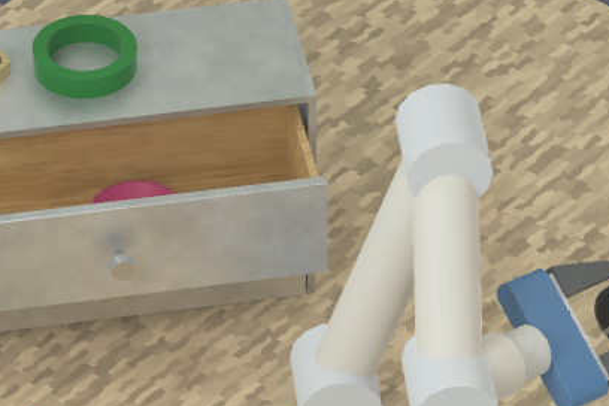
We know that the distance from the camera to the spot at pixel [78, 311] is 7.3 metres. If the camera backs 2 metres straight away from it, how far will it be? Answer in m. 9.3 metres
